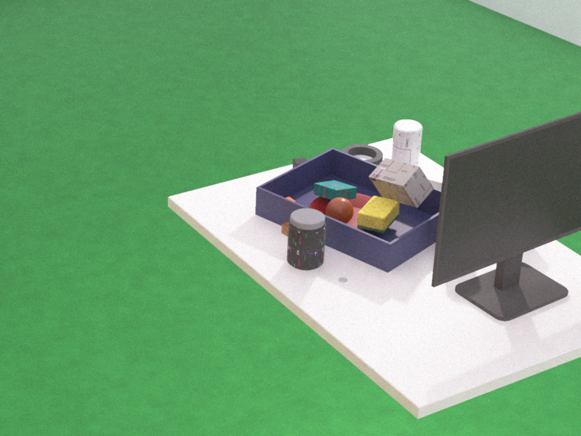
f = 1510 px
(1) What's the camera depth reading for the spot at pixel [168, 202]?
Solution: 3.73 meters
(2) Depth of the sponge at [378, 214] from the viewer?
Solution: 3.55 meters
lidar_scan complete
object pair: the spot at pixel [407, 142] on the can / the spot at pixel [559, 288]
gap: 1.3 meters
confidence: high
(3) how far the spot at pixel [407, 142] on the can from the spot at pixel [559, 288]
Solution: 1.3 meters
